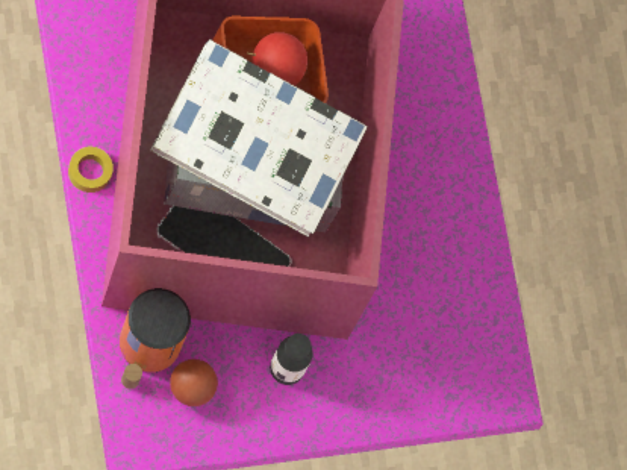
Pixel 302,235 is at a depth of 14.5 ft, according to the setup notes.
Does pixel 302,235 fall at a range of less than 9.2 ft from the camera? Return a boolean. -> false
